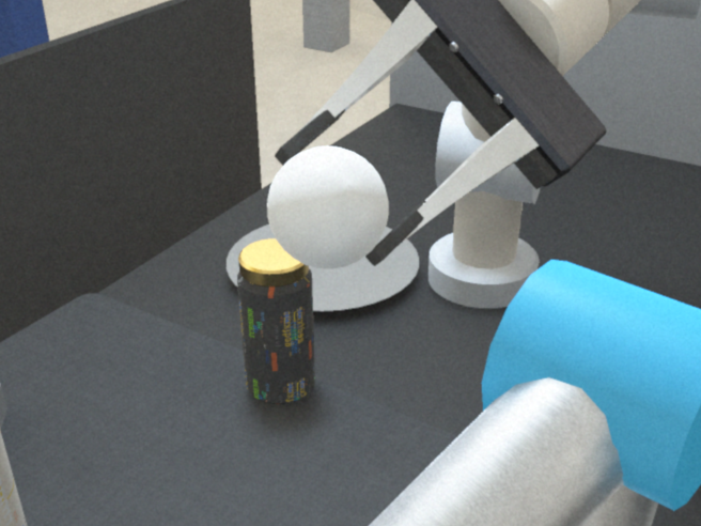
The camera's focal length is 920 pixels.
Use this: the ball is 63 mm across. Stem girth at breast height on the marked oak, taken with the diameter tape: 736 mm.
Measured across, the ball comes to 63 mm.
